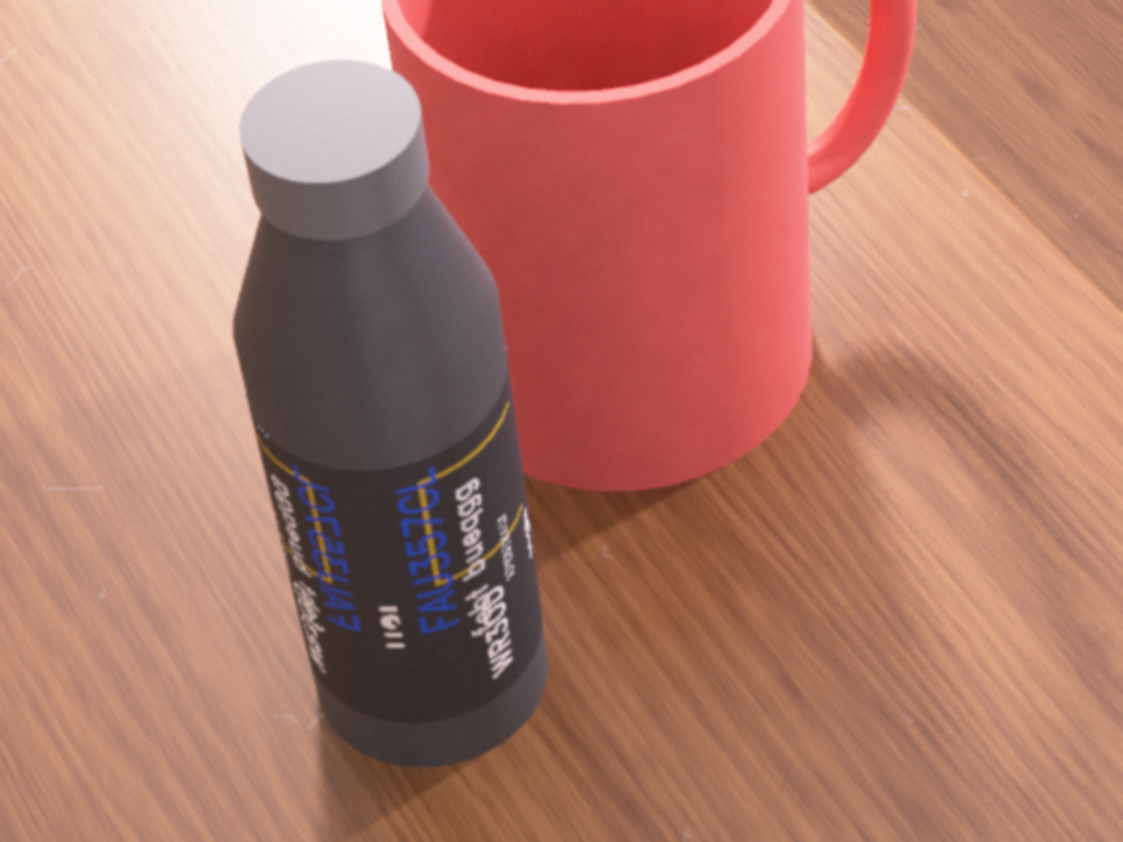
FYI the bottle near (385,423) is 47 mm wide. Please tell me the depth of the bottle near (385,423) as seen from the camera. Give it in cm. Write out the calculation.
Real size = 4.7 cm (from the question)
Edge pixels: (256, 441), (509, 384)
Apparent size = √((509 − 256)² + (441 − 384)²) = 259 px
Focal length ≈ 2910 px
Distance from the camera = focal length × real size / apparent size = 2910 × 4.7 / 259 = 52.8 cm
